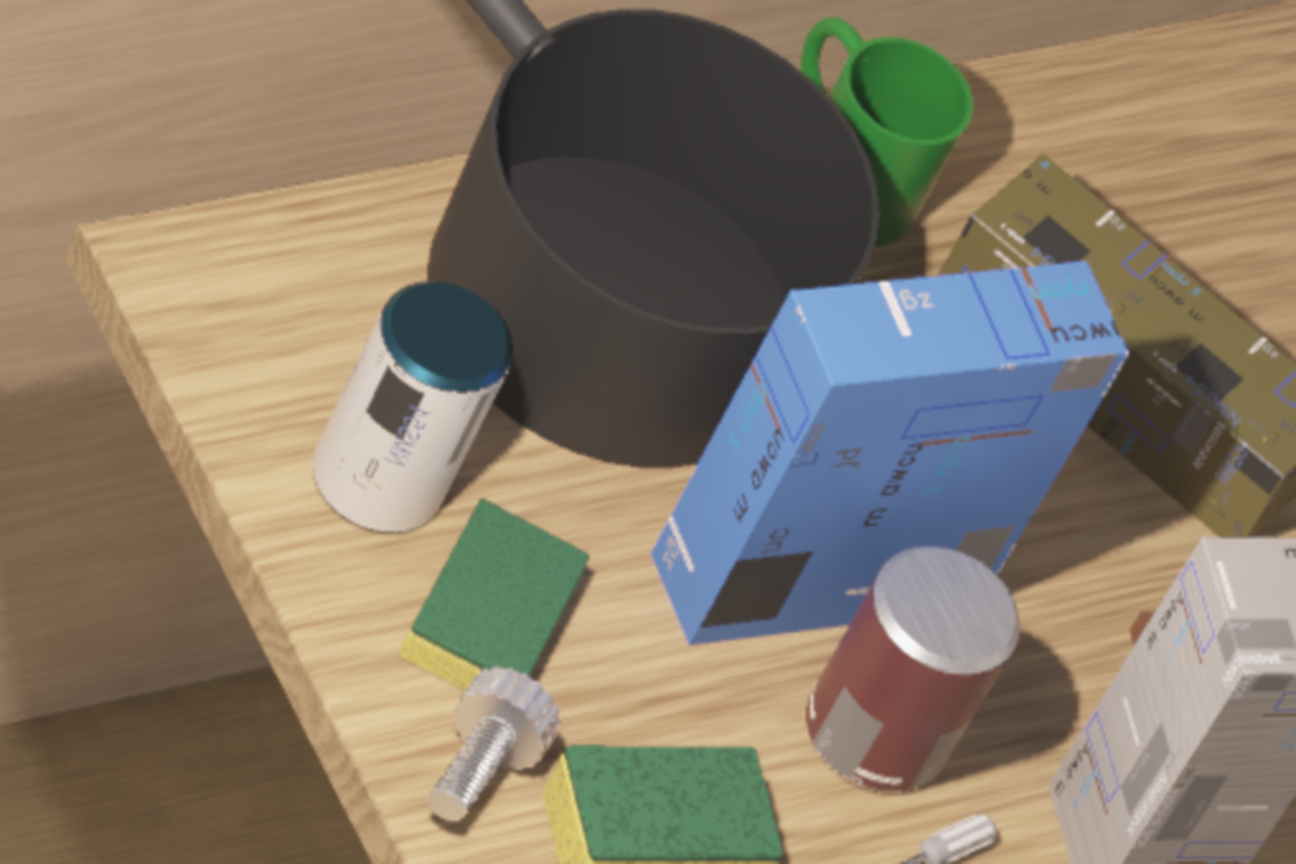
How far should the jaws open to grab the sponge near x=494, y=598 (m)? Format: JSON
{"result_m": 0.06}
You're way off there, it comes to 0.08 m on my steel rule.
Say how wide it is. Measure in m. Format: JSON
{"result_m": 0.08}
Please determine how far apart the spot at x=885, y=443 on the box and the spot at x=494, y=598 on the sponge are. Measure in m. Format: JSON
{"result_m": 0.27}
